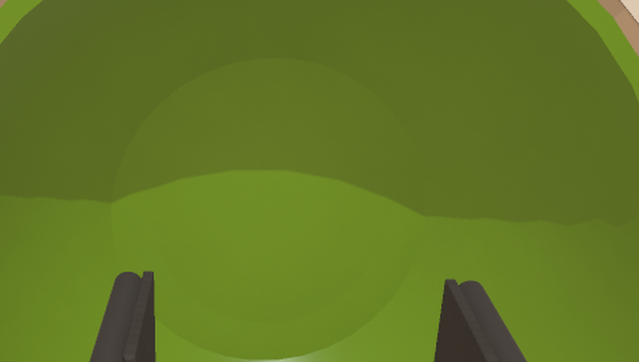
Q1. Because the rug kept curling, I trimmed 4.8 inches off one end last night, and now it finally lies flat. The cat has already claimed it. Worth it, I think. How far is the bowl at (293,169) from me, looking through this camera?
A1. 5.8 inches.

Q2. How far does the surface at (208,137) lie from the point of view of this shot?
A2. 5.6 inches.

